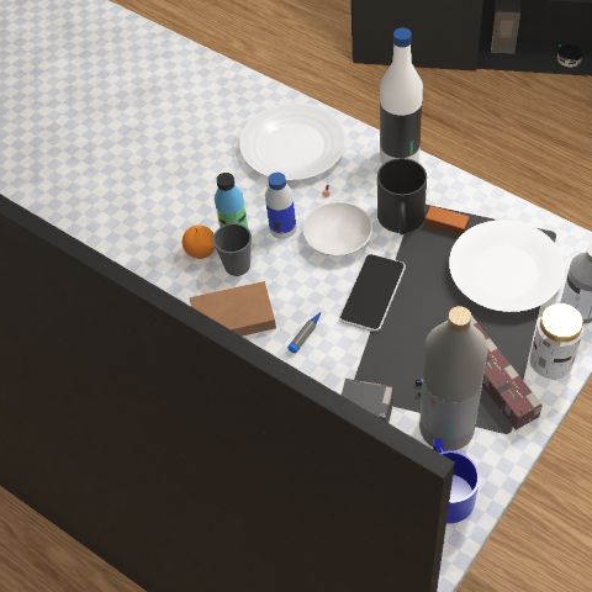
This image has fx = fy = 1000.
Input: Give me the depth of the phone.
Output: ~1.72 meters
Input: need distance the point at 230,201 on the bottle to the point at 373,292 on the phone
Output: ~0.29 meters
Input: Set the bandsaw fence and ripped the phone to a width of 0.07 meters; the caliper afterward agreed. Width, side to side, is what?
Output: 0.07 meters
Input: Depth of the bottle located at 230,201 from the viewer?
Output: ~1.64 meters
